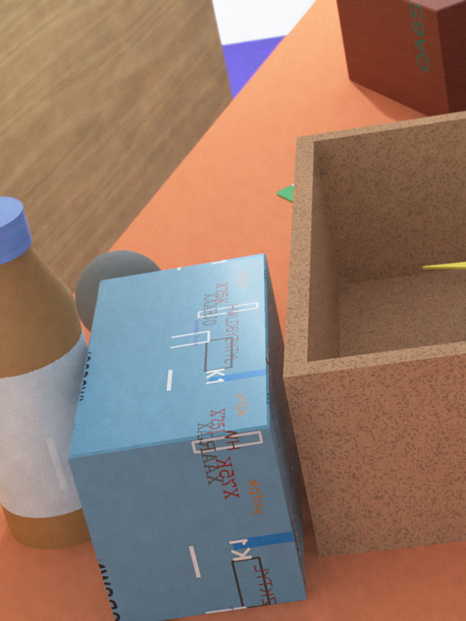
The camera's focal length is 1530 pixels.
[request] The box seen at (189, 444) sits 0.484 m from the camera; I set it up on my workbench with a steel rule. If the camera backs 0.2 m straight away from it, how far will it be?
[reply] It works out to 0.684 m.
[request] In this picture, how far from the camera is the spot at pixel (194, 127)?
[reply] Depth: 1.676 m.
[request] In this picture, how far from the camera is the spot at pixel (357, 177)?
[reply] That's 0.671 m.
